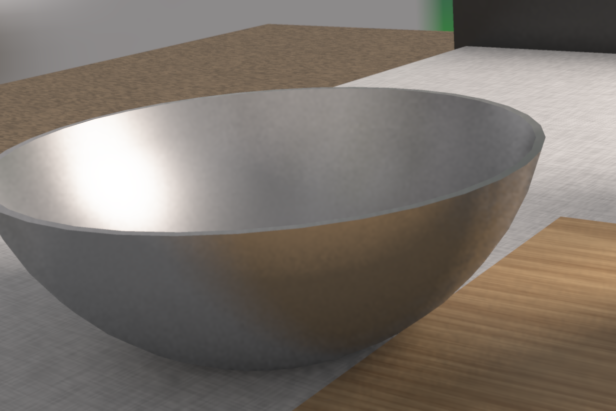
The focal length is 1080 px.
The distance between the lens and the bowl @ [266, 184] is 43.9 centimetres.
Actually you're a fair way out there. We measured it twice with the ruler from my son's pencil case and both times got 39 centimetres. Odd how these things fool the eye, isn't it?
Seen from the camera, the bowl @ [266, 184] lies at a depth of 39 centimetres.
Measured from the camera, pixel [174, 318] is 26.2 centimetres away.
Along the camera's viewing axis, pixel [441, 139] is 36.7 centimetres out.
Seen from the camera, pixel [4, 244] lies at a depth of 42.9 centimetres.
